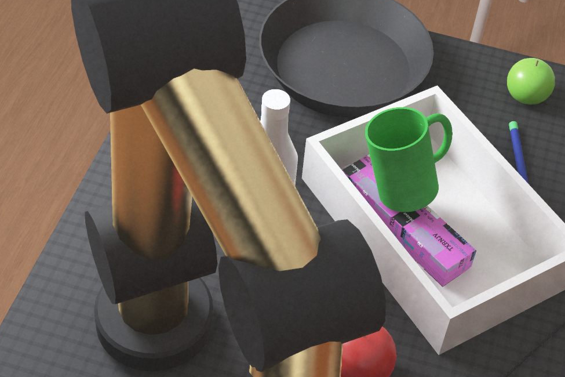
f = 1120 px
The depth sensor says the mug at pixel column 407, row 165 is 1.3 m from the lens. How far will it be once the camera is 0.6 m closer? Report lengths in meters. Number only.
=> 0.7
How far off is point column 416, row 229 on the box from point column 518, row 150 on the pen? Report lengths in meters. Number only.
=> 0.23
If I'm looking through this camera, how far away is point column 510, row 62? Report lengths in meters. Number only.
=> 1.61
